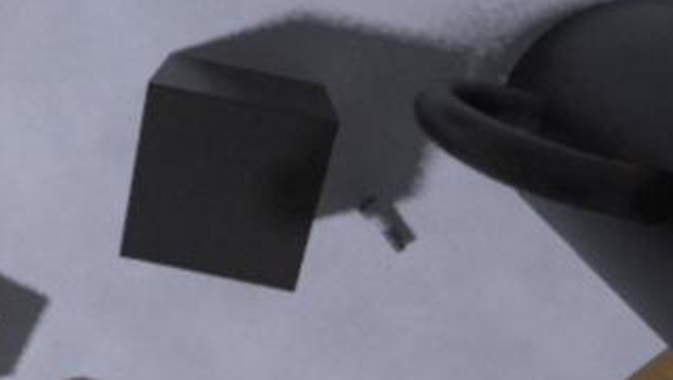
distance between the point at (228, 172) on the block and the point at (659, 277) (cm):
9
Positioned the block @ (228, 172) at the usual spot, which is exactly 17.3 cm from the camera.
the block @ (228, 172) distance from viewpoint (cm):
17.3
